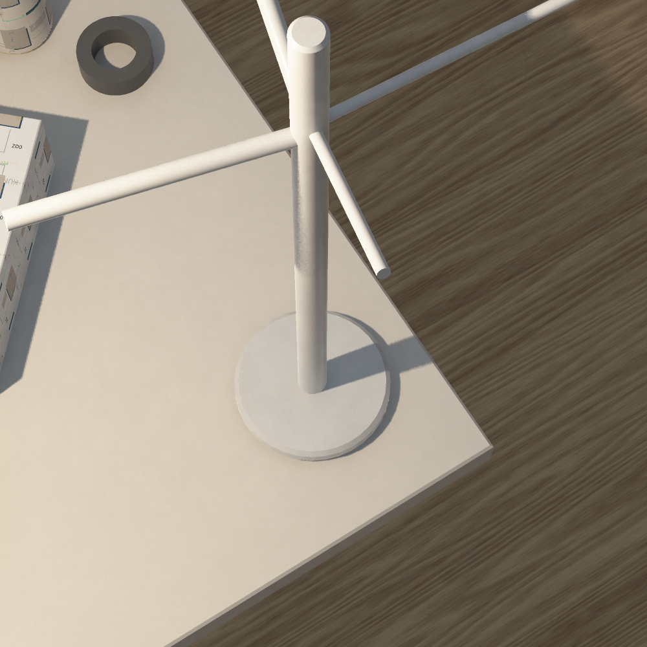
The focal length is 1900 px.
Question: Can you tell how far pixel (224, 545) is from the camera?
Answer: 4.1 feet.

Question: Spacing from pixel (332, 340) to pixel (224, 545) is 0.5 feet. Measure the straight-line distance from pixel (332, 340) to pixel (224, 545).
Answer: 0.5 feet.

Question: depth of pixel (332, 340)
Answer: 4.1 feet.

